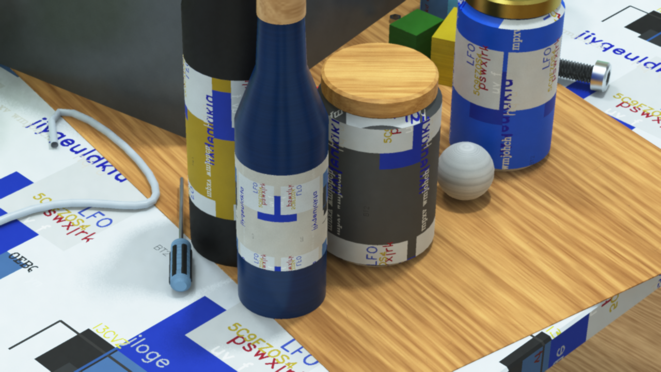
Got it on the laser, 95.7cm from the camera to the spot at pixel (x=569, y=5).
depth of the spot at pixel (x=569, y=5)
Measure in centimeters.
95.7cm.
